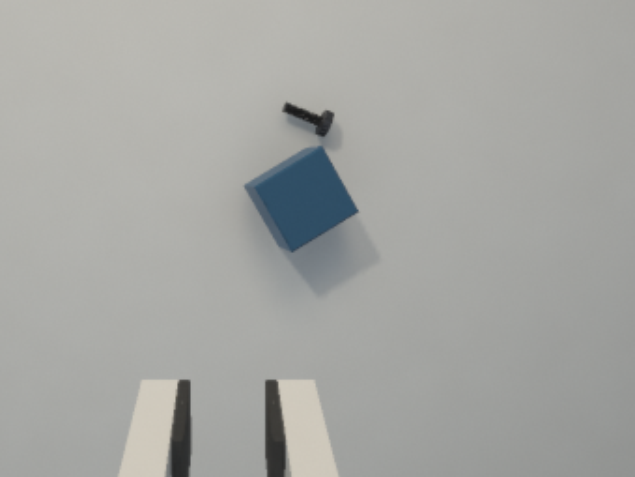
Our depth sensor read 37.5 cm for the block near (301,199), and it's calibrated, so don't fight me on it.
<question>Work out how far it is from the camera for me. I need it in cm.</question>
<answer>37.5 cm</answer>
